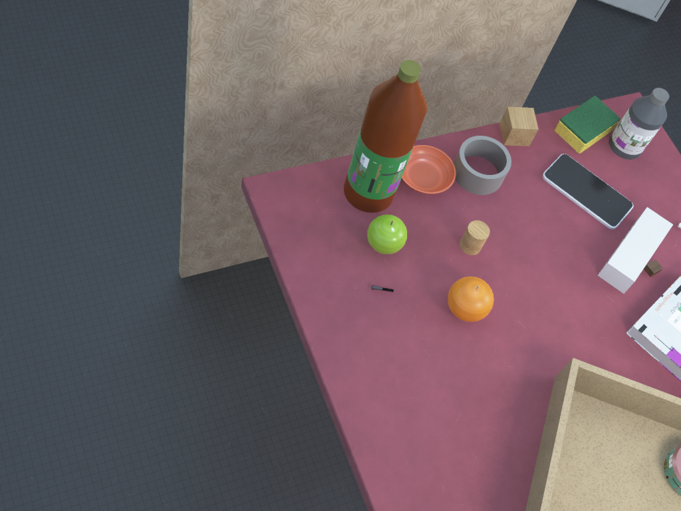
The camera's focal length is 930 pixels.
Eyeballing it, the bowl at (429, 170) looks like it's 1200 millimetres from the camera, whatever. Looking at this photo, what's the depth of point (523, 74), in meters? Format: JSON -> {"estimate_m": 2.13}
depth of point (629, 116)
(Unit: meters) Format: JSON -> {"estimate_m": 1.66}
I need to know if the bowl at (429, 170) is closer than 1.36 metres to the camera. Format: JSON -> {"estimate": false}
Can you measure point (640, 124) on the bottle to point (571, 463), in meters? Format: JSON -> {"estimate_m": 0.63}
